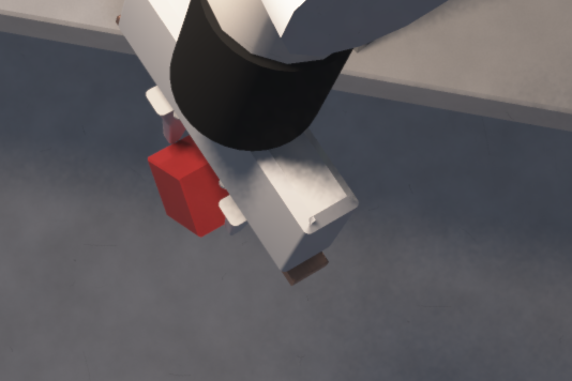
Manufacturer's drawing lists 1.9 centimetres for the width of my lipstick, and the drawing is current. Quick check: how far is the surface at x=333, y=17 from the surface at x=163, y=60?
The surface at x=333, y=17 and the surface at x=163, y=60 are 18.2 centimetres apart.
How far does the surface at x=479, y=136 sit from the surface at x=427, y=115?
The surface at x=427, y=115 and the surface at x=479, y=136 are 5.2 centimetres apart.
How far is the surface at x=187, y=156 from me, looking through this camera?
The surface at x=187, y=156 has a depth from the camera of 74.5 centimetres.
